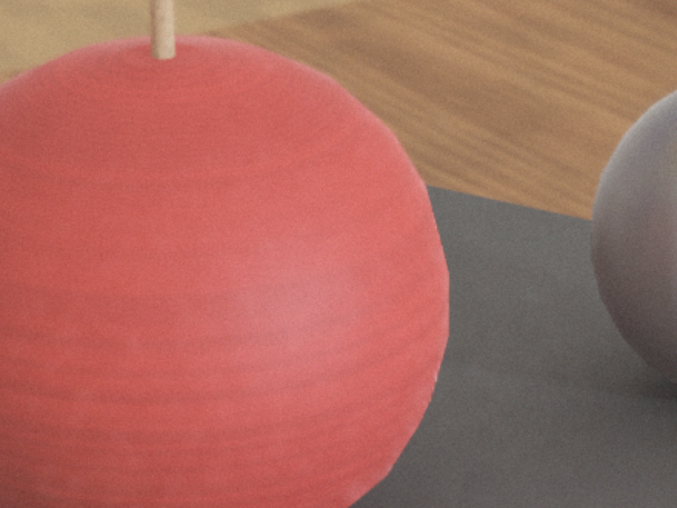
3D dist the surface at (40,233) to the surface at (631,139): 3.5 in
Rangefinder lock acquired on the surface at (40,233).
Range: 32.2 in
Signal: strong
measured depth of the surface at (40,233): 32.2 in
